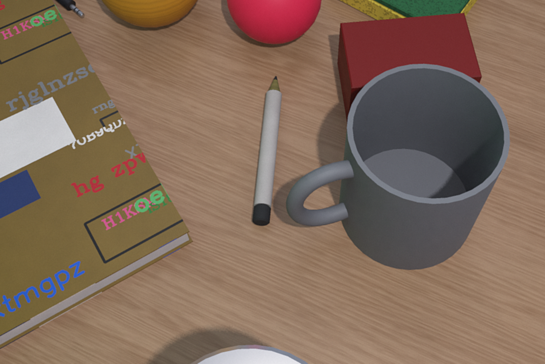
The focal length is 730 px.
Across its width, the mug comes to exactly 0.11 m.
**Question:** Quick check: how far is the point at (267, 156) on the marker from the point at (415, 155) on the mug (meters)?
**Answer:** 0.13 m

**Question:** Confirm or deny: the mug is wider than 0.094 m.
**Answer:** Yes

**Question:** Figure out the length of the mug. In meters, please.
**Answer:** 0.164 m

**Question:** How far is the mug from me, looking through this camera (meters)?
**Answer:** 0.641 m

